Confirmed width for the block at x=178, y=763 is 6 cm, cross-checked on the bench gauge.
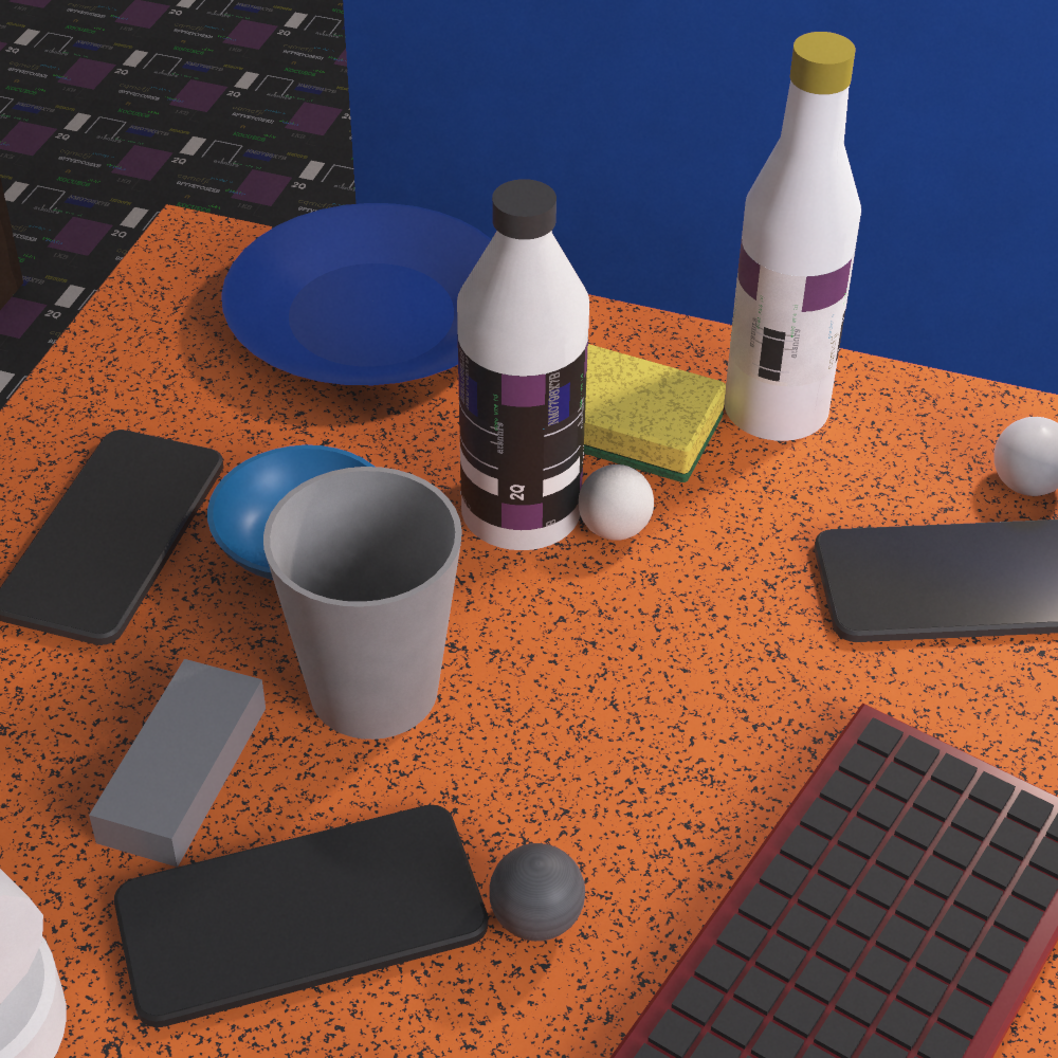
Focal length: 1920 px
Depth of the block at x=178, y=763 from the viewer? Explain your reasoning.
Physical span ≈ 6.0 cm (given)
Opposite edges: (137, 737), (223, 785)
Span in the image = √((223 - 137)² + (785 - 737)²) = 98 px
Depth = focal length × physical span / span in the image = 1920 × 6.0 / 98 = 117.6 cm
